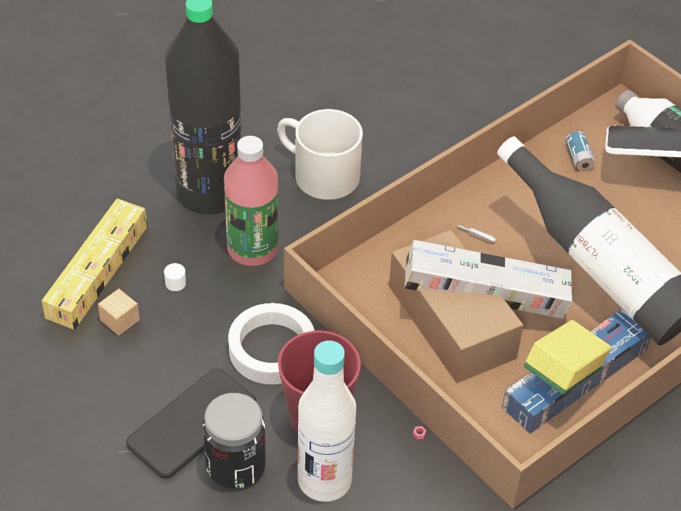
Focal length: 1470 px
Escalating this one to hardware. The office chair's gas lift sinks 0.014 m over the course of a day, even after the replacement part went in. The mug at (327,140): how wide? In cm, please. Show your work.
Distance from the camera ≈ 187.3 cm
Edge pixels: (296, 162), (361, 146)
Size in pixels = √((361 - 296)² + (162 - 146)²) = 67 px
True size = distance from the camera · size in pixels / focal length = 187.3 · 67 / 1470 = 8.5 cm
